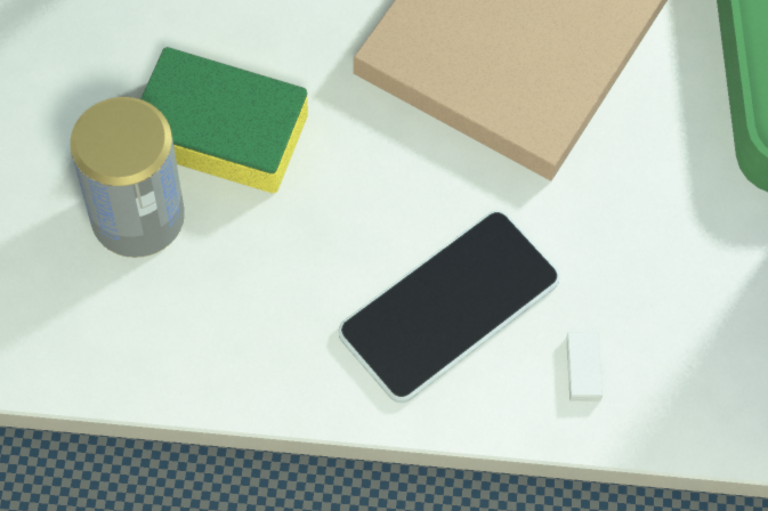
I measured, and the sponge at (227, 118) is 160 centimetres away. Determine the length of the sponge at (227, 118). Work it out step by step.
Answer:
Depth ≈ 160.0 cm, as given
Endpoints: (141, 96), (295, 142)
Apparent size = sqrt((295 - 141)^2 + (142 - 96)^2) = 161 px
Focal length ≈ 1930 px
Physical size = depth * apparent size / focal length = 160.0 * 161 / 1930 = 13.3 cm
